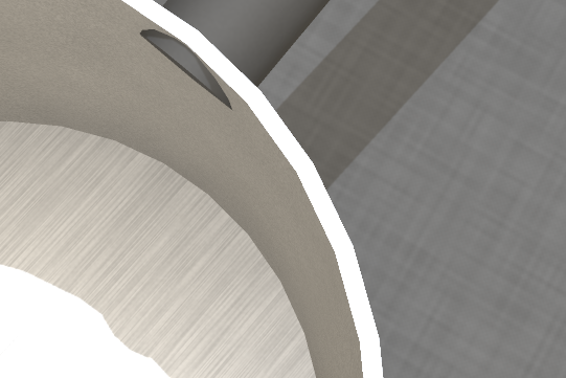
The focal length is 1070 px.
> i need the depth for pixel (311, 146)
It's about 10.7 inches away.
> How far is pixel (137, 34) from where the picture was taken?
Roughly 7.4 inches from the viewpoint.
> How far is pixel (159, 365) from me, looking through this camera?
10 inches or so.
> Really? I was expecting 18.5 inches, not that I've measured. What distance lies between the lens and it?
Looks like 10 inches.
